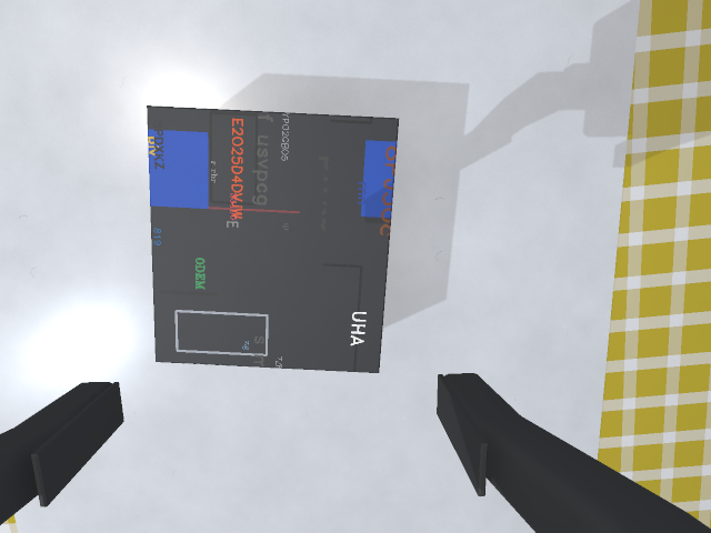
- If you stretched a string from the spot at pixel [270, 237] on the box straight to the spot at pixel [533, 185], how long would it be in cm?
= 16.9
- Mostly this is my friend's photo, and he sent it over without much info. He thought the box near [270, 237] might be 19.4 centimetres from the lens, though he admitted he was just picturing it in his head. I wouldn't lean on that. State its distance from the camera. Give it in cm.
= 18.4
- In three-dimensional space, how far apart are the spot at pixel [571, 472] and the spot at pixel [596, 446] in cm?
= 27.2
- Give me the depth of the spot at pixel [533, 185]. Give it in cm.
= 24.6
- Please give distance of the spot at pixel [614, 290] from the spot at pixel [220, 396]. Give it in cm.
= 27.5
